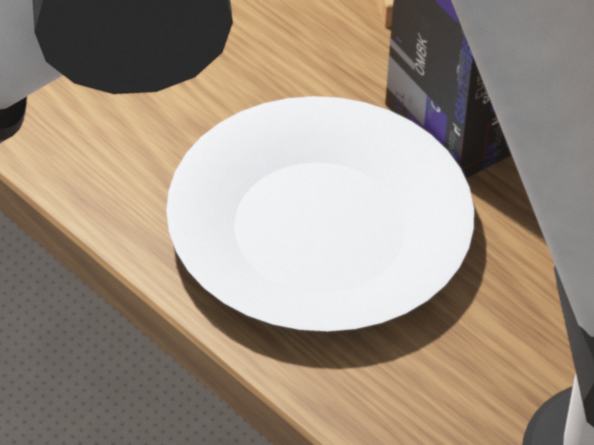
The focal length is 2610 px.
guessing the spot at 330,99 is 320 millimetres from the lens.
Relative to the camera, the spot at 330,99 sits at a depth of 1302 millimetres.
